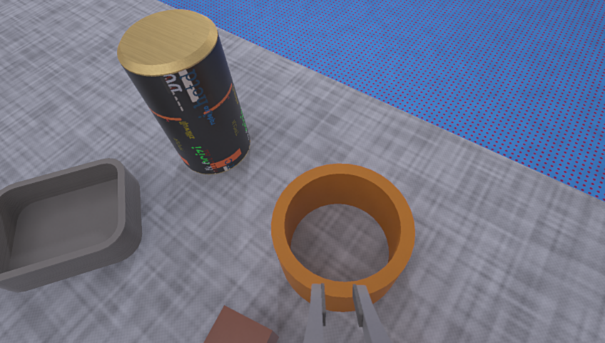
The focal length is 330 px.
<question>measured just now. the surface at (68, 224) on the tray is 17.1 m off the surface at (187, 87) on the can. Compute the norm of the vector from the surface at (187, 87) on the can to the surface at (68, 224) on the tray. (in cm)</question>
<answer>Roughly 17.1 cm. The 17.1 m figure must have the wrong number or unit.</answer>
